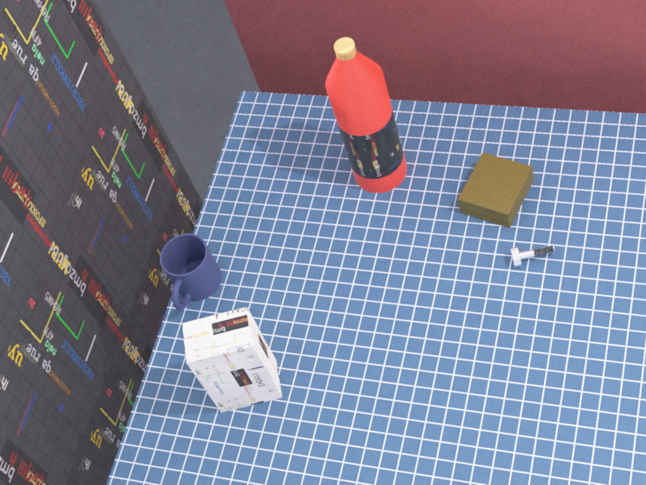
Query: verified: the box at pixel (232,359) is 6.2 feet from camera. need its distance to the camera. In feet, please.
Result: 6.2
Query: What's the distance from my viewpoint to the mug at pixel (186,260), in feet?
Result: 7.3
